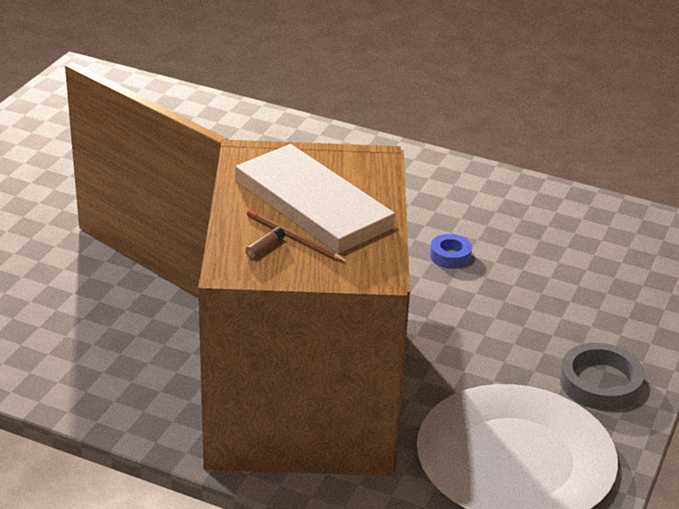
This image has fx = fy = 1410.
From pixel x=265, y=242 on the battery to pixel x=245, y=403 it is 0.18 metres.
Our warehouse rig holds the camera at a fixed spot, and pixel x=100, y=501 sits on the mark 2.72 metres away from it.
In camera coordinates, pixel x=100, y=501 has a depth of 2.72 metres.
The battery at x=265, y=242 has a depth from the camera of 1.5 metres.
